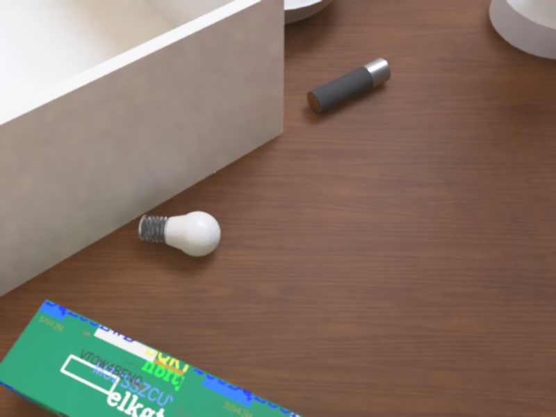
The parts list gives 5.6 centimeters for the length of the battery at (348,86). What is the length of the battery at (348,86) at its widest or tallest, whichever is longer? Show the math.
Real size = 5.6 cm, as given
So the length is 5.6 cm.
